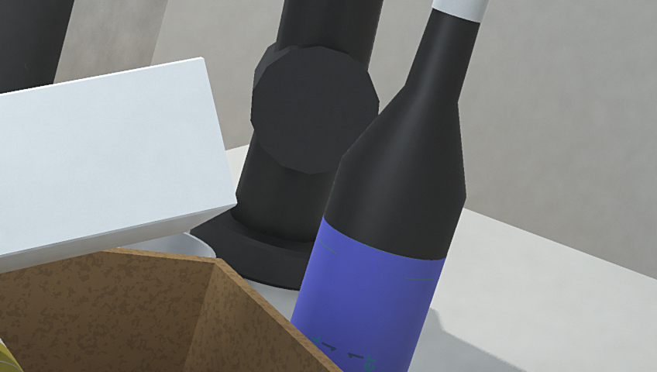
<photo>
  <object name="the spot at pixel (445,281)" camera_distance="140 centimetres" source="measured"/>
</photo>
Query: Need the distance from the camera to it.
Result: Seen from the camera, the spot at pixel (445,281) lies at a depth of 140 centimetres.
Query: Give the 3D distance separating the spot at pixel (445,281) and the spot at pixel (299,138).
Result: The 3D distance between the spot at pixel (445,281) and the spot at pixel (299,138) comes to 31.2 centimetres.
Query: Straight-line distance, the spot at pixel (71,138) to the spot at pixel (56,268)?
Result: Straight-line distance, the spot at pixel (71,138) to the spot at pixel (56,268): 25.4 centimetres.
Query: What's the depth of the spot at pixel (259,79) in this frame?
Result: Measured from the camera, the spot at pixel (259,79) is 116.2 centimetres away.
